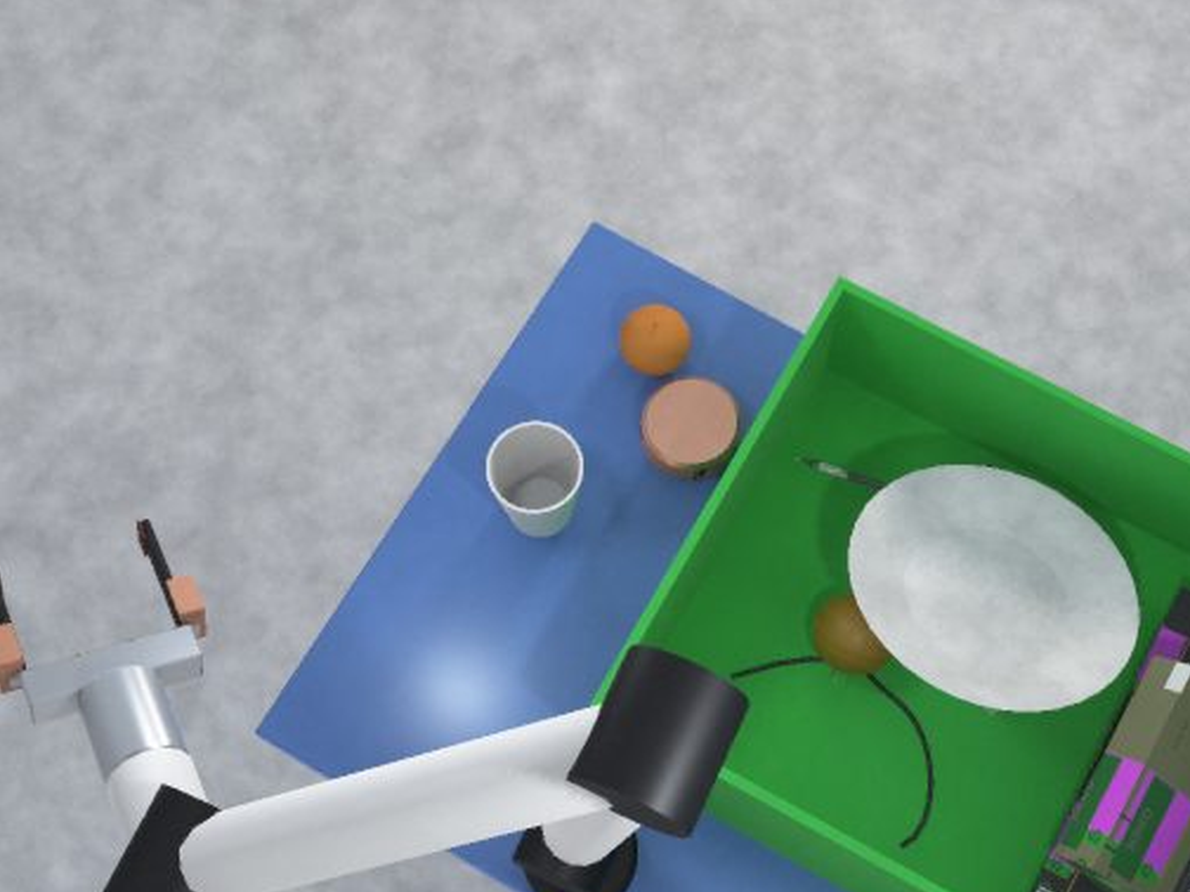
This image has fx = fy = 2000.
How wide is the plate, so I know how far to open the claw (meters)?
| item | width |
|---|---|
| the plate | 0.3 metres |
0.3 metres wide.

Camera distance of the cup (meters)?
That's 2.23 metres.

